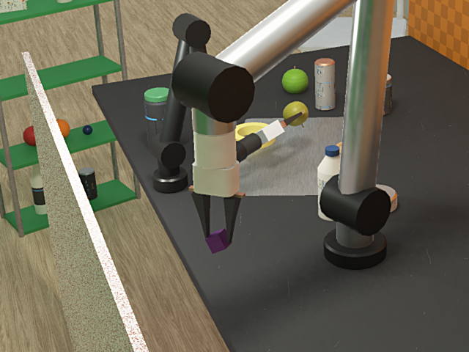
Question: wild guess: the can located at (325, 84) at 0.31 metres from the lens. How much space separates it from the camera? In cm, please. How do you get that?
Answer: Real size ≈ 14.1 cm
Endpoints: (324, 58), (325, 111)
Apparent size = √((325 − 324)² + (111 − 58)²) = 53 px
Focal length ≈ 950 px
Distance from the camera = focal length × real size / apparent size = 950 × 14.1 / 53 = 252.7 cm
